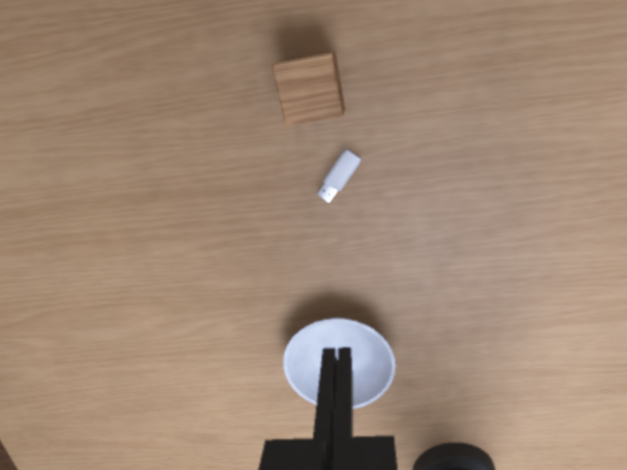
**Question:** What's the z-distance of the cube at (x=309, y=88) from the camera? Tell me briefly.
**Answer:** Depth: 12.3 inches.

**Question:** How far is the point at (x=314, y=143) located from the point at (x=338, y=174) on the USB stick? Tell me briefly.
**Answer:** roughly 1.2 inches

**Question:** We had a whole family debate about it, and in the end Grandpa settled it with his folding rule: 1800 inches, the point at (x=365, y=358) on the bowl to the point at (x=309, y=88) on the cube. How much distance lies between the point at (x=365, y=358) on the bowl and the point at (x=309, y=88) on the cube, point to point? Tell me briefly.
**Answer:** That 1800 inches doesn't fit this picture. I'd estimate 10 inches.

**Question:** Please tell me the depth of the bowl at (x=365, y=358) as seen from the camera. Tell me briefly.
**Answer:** Its depth is about 17.1 inches.

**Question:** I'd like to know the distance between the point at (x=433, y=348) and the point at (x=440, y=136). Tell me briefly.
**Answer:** Roughly 7.8 inches.

